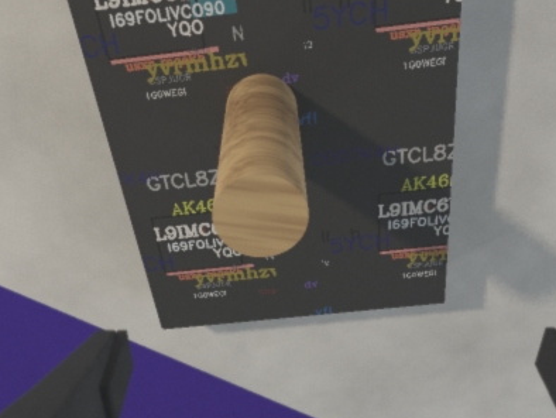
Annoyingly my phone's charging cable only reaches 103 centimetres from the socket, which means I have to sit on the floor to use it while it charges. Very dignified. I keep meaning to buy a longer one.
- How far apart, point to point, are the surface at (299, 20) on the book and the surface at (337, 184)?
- It's about 7 centimetres.
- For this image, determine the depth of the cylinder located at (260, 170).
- 17 centimetres.
